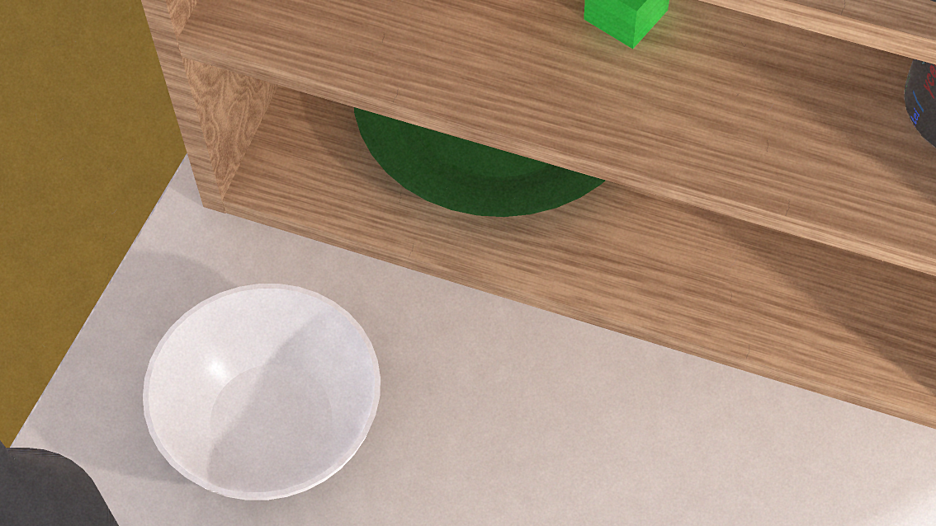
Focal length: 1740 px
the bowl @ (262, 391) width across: 12 cm
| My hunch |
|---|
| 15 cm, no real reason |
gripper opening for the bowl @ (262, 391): 12 cm
